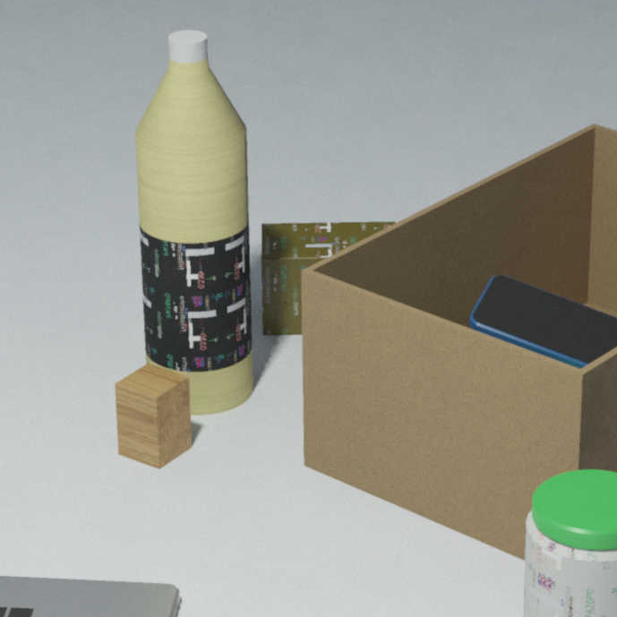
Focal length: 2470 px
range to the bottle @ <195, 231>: 1.95 m
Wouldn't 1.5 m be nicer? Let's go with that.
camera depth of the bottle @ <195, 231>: 1.95 m
